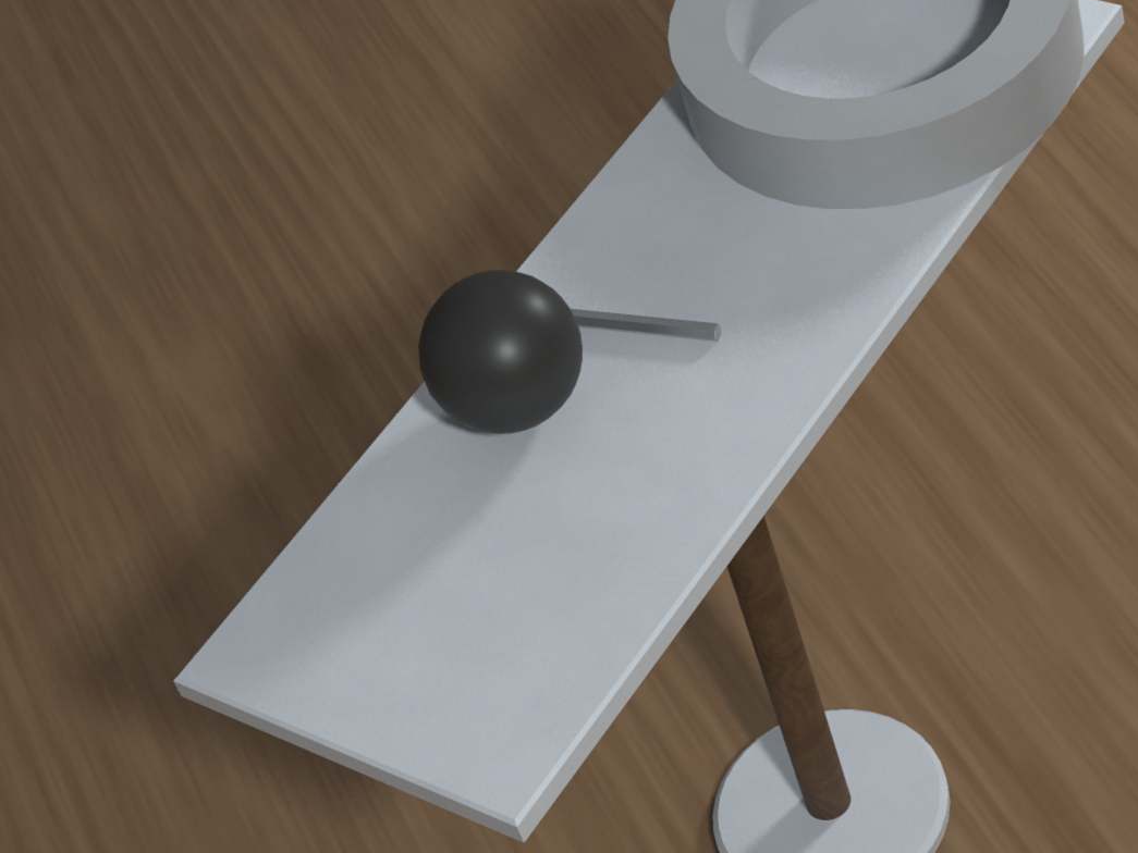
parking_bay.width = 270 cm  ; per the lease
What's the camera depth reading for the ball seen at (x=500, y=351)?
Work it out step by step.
Physical size ≈ 3.9 cm
Edge pixels: (442, 294), (558, 409)
Apparent size = √((558 − 442)² + (409 − 294)²) = 163 px
Focal length ≈ 3020 px
Depth = focal length × physical size ÷ apparent size = 3020 × 3.9 ÷ 163 = 72.3 cm
